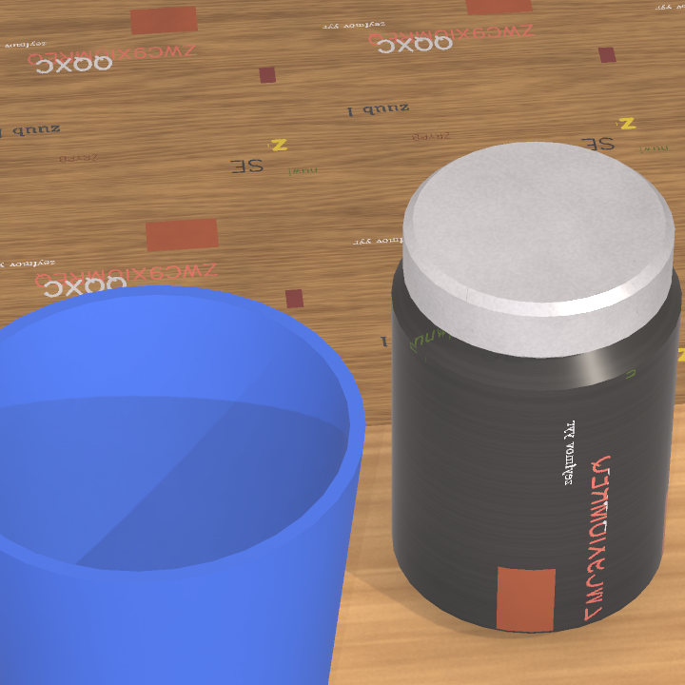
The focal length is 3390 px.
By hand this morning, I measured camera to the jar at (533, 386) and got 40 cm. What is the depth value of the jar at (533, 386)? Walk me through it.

Depth ≈ 40.0 cm (from the question)
No estimate is needed, so the answer is 40.0 cm.
